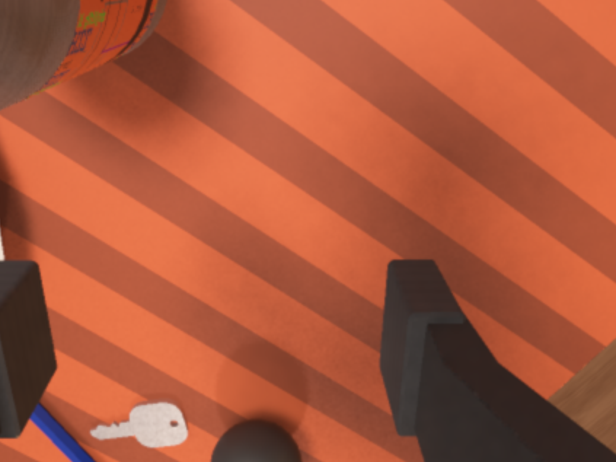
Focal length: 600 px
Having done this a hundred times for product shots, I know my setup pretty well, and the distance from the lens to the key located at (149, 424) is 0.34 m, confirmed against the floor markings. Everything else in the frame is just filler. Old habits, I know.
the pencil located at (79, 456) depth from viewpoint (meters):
0.34
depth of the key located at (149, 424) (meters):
0.34
